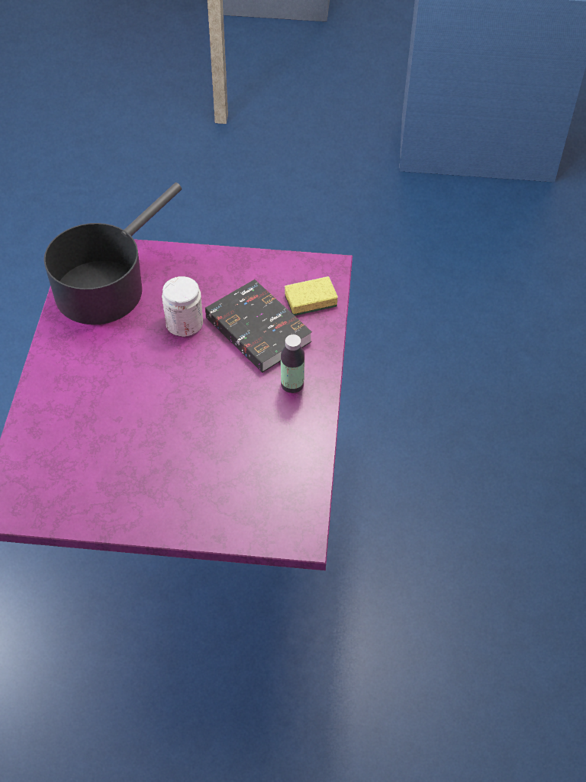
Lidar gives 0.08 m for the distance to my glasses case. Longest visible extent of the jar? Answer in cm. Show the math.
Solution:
Depth ≈ 221.1 cm
Edges: (179, 276), (185, 335)
Size in the image = √((185 − 179)² + (335 − 276)²) = 59 px
Focal length ≈ 1040 px
Real size = depth × size in the image / focal length = 221.1 × 59 / 1040 = 12.5 cm
